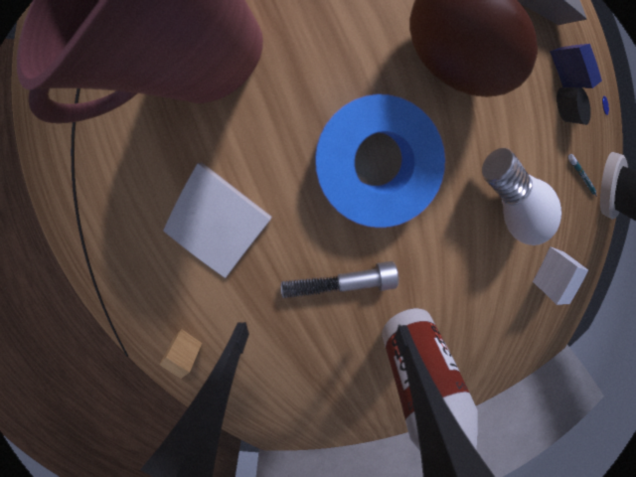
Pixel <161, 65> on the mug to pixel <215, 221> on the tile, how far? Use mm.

99

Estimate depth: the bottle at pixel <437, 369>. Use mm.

117

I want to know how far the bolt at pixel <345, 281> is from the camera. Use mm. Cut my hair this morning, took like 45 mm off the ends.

142

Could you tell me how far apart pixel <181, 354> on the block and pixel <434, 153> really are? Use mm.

242

